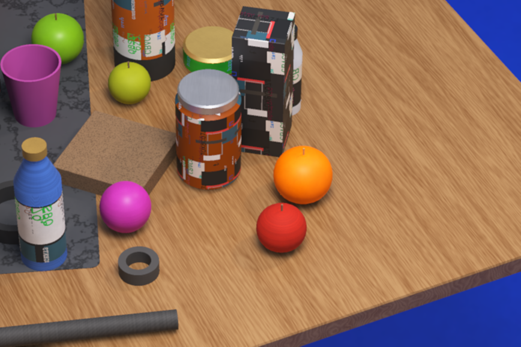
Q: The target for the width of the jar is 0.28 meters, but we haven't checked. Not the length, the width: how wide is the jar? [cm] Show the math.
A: Depth ~ 238.8 cm
Opposite edges: (176, 129), (240, 129)
Size in the image = 240 - 176 = 64 px
Focal length ~ 1840 px
Actual size = depth * size in the image / focal length = 238.8 * 64 / 1840 = 8.3 cm
